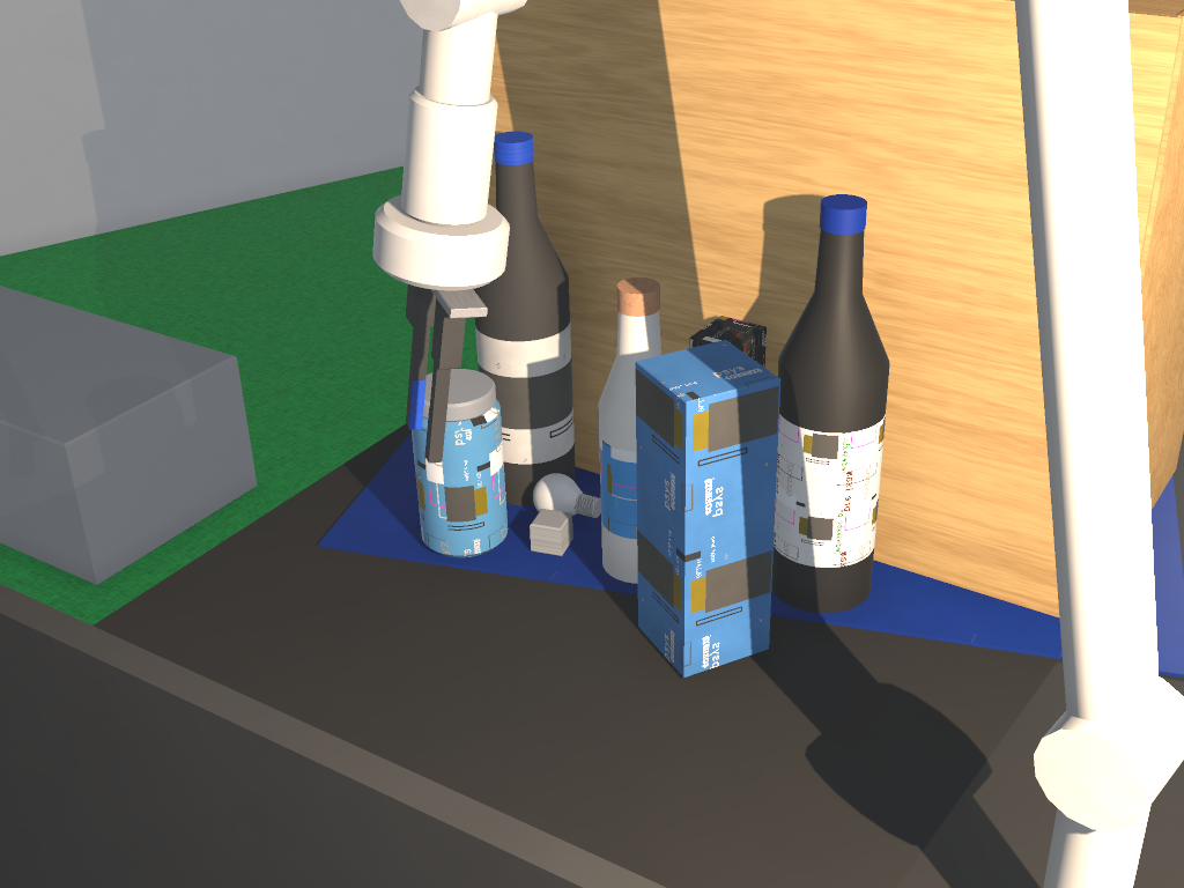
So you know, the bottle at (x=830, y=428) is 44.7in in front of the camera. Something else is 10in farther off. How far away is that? 54.7in.
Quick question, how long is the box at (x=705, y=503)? Approximately 10.3in.
